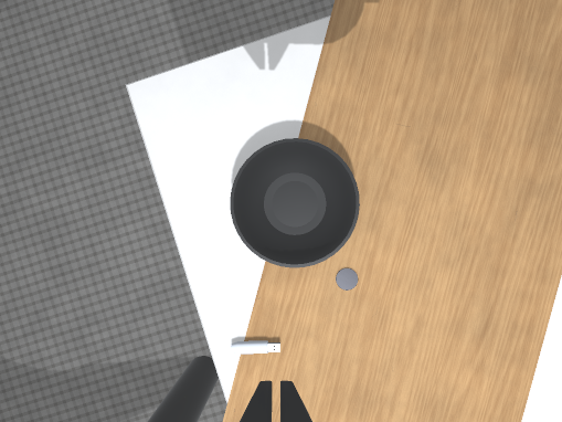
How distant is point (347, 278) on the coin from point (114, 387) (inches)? 40.4 in
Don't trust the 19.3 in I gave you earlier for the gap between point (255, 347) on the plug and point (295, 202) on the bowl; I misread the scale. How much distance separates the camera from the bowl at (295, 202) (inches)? 16 in
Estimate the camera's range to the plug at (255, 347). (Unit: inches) 15.7 in
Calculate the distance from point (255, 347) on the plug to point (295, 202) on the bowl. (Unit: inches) 5.6 in
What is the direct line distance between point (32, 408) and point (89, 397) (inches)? 6.6 in
